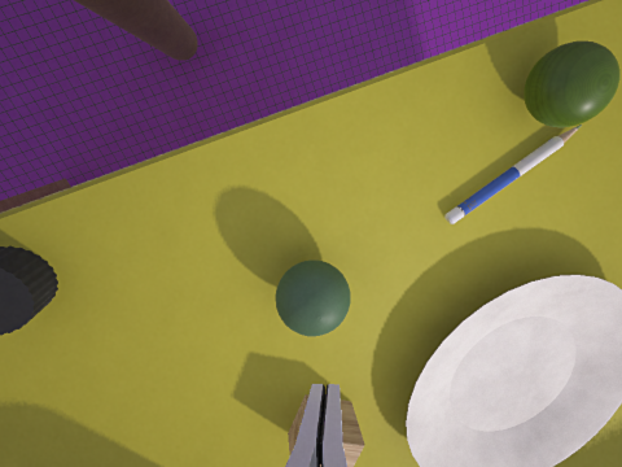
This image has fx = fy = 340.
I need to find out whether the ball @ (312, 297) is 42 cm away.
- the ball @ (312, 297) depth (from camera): 16 cm
